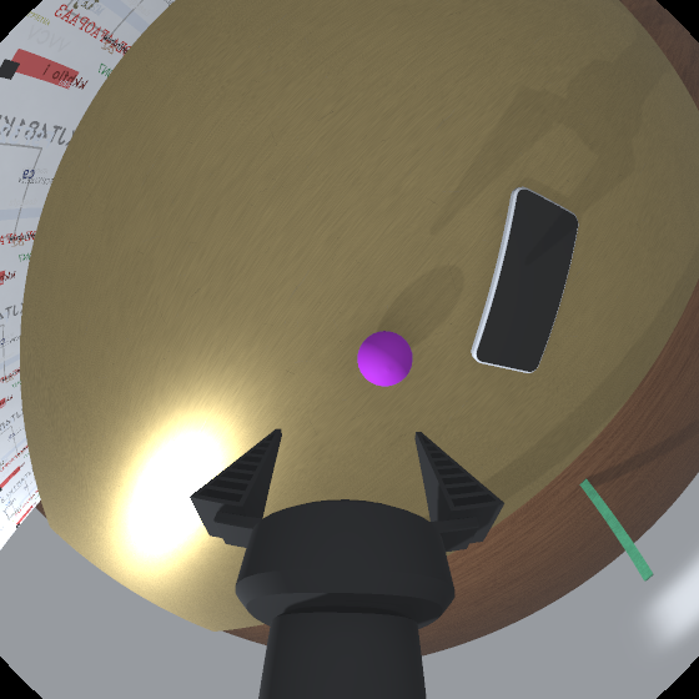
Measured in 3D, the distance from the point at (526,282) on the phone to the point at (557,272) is 3.5 centimetres.
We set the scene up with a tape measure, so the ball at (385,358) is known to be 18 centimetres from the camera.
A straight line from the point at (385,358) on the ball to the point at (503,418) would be 14.8 centimetres long.
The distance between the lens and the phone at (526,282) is 18.8 centimetres.
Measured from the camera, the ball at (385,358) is 18 centimetres away.
